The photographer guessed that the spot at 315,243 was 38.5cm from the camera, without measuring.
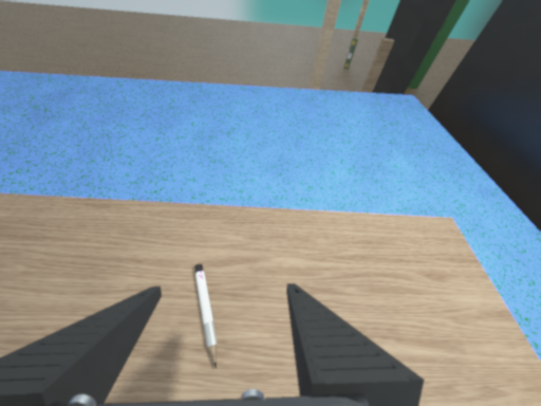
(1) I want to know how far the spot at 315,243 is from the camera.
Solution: The camera depth at the spot at 315,243 is 25.7cm.
